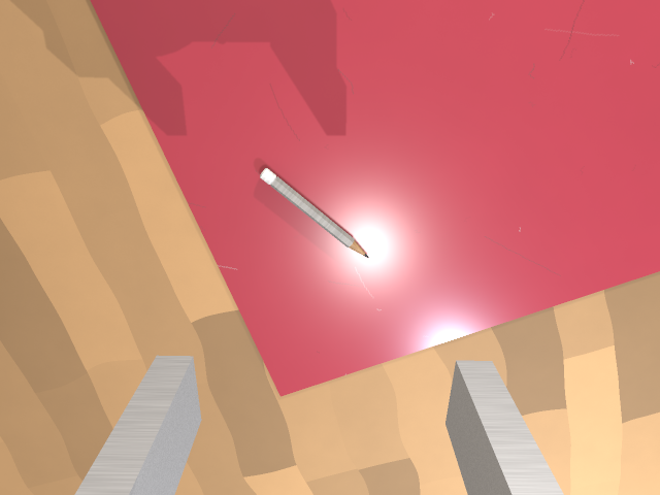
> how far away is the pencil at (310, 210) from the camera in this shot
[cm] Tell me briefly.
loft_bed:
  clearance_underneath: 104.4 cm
27.2 cm.
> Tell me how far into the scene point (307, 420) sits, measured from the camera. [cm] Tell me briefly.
Maybe 33.3 cm.
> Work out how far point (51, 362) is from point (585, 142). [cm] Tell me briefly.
Approximately 39.2 cm.
